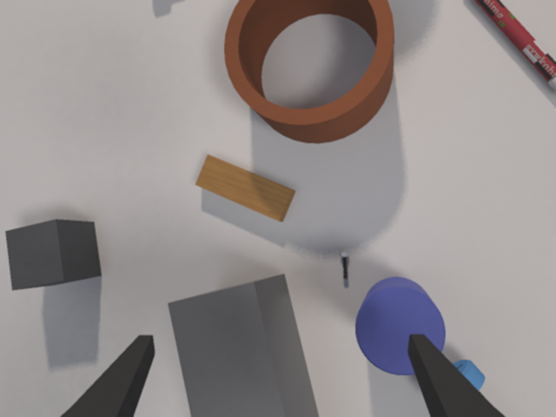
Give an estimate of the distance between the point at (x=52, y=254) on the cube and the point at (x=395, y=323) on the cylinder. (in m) Around 0.21 metres.
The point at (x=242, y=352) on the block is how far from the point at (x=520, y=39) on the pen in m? Around 0.228 metres.
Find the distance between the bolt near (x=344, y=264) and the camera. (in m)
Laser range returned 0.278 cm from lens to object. I think there's been a mix-up: it looks like 0.278 metres, not 0.278 cm.
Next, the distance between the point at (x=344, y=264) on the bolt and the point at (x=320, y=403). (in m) Around 0.086 metres.
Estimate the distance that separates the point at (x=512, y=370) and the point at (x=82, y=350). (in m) Around 0.274 metres.
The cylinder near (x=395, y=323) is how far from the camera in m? Around 0.211 metres.
